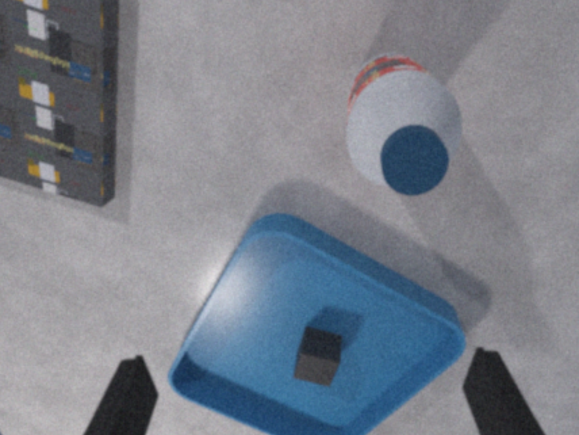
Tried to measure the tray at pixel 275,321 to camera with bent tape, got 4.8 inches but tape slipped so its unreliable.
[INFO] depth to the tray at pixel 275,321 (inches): 17.3
